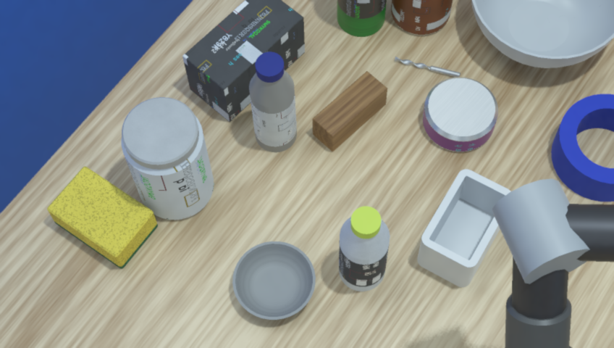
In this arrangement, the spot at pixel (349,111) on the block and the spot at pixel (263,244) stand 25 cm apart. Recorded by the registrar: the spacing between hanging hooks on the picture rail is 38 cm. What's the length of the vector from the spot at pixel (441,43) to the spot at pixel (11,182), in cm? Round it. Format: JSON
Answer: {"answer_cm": 90}
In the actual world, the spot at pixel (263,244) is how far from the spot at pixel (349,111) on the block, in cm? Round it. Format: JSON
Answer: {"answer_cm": 25}
